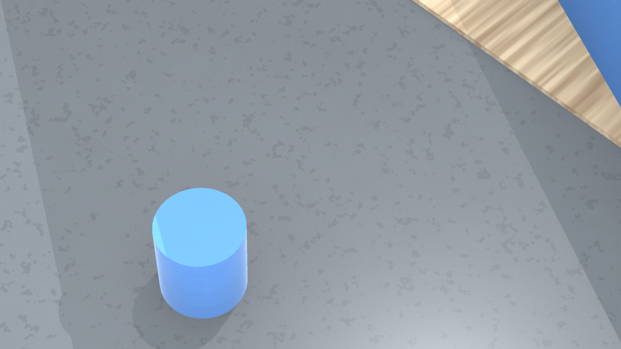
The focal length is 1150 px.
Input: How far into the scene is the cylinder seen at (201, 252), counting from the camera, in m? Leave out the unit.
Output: 0.292
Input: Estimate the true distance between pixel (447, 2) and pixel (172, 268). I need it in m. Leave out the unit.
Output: 0.144
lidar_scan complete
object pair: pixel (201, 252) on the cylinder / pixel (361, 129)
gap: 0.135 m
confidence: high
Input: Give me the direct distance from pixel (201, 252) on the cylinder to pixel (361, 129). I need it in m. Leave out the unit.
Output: 0.135
